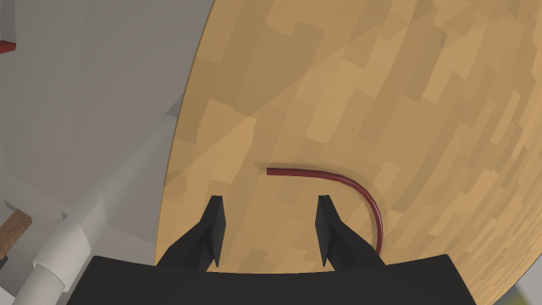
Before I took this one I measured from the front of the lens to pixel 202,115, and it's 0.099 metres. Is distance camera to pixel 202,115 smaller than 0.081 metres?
no
